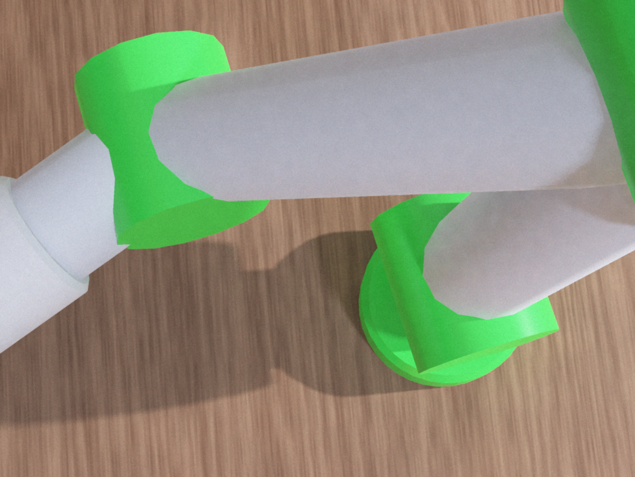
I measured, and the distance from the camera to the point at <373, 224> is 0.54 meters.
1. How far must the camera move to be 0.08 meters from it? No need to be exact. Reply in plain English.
Going by the figure you gave, it's 0.46 meters.
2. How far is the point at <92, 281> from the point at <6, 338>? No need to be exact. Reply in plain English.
It comes to 0.15 meters.
